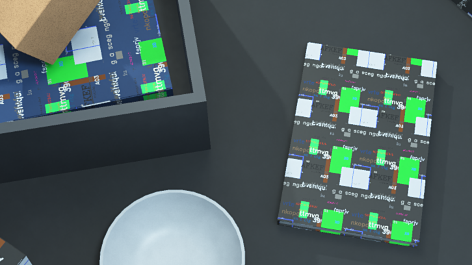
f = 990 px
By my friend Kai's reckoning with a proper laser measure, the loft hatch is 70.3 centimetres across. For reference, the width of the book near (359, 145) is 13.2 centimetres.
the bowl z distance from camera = 91.7 centimetres
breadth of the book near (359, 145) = 13.2 centimetres
